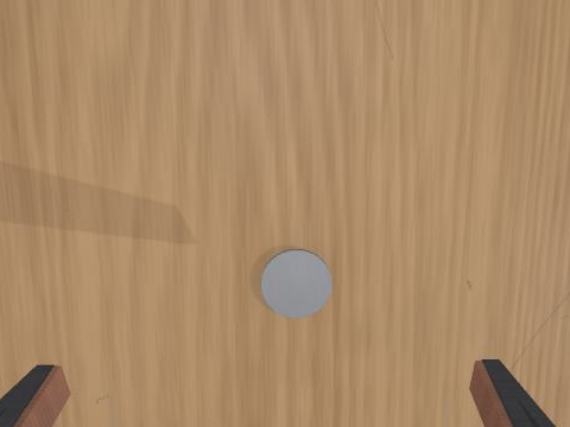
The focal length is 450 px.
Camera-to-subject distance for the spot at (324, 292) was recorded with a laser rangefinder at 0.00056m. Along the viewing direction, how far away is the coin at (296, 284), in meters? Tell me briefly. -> Roughly 0.156m from the viewpoint.
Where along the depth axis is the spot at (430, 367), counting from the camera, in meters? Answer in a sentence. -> The camera is 0.163m from the spot at (430, 367).
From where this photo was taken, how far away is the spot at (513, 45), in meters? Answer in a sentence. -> It's roughly 0.144m from the lens.
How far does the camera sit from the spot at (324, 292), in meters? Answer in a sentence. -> It looks closer to 0.156m, so I'd double-check that 0.00056m.
